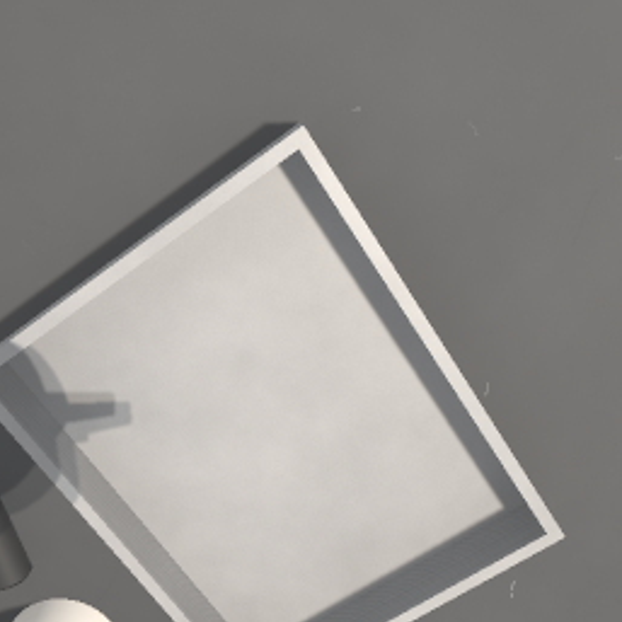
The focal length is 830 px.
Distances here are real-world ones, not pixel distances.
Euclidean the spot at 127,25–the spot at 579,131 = 17.5 centimeters.
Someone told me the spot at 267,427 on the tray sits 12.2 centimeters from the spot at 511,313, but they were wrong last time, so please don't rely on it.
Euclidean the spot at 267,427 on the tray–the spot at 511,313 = 11.3 centimeters.
